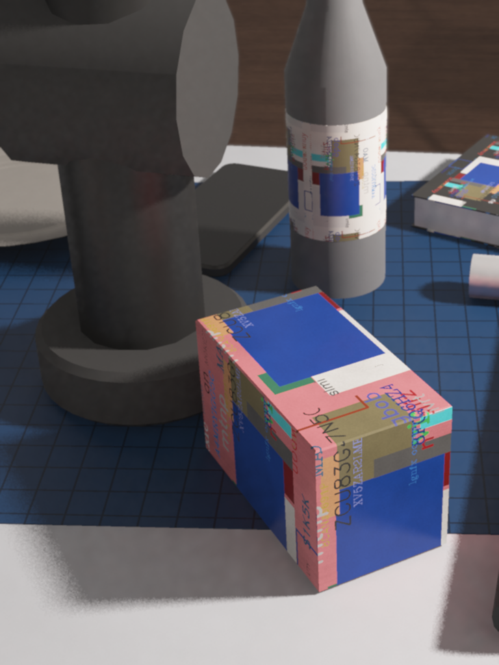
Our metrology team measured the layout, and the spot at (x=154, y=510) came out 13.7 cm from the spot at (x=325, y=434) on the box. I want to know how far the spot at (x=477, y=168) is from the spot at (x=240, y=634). Approximately 49.3 cm
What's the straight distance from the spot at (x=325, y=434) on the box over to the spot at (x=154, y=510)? 13.7 cm
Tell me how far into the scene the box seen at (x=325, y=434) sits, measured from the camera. Approximately 57.6 cm
